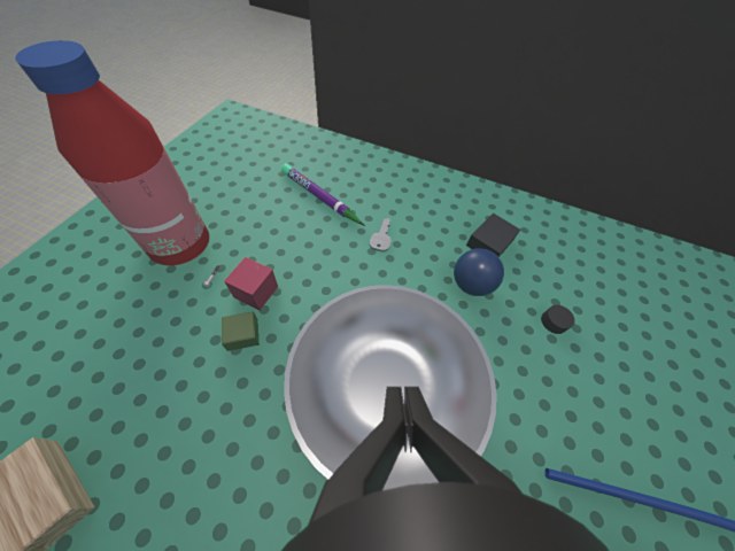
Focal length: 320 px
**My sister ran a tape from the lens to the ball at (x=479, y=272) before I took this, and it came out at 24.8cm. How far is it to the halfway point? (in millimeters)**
124

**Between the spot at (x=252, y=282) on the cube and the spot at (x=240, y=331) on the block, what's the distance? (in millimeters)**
36

